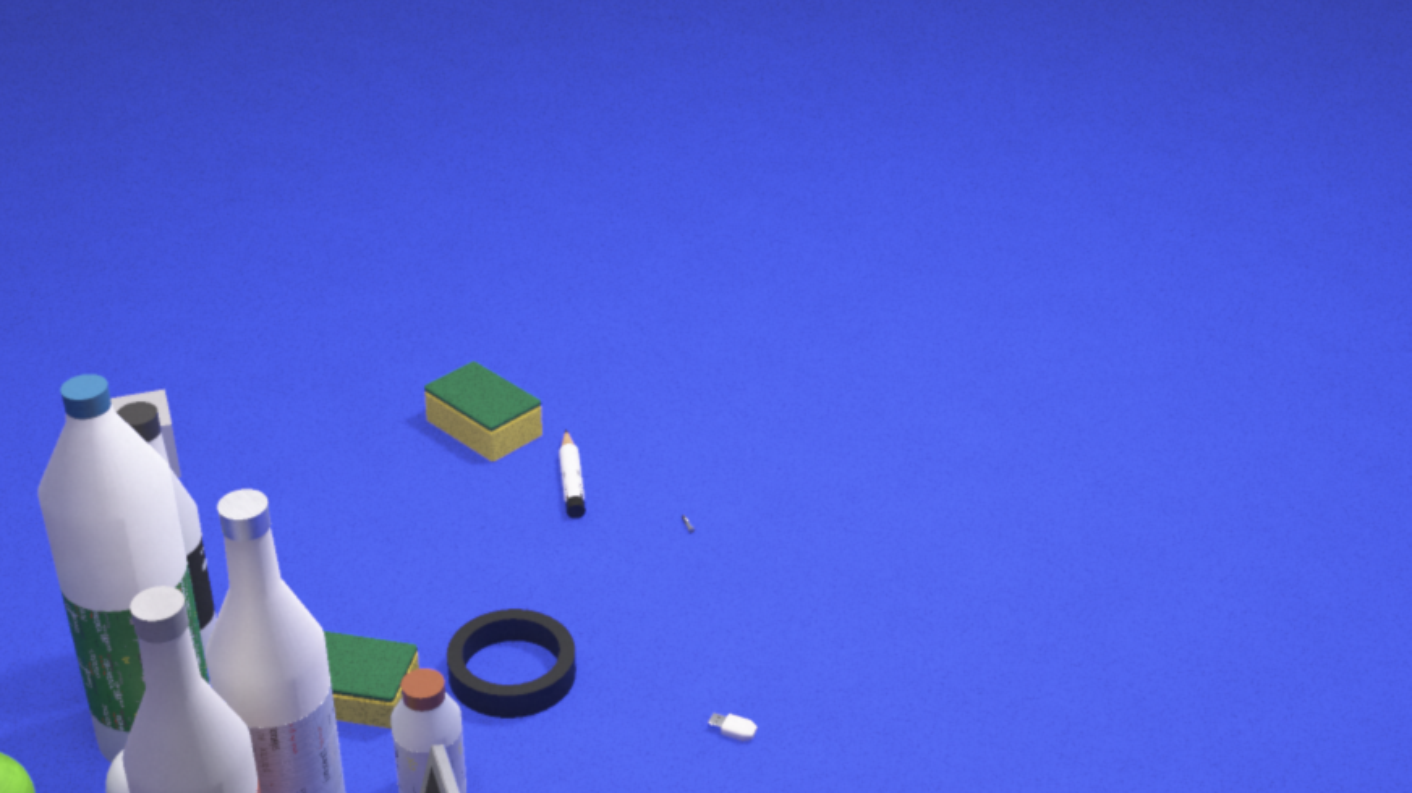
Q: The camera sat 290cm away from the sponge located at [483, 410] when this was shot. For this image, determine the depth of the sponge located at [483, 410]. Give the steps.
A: Distance from the camera ~ 290.0 cm (from the question)
No estimate is needed, so the answer is 290.0 cm.
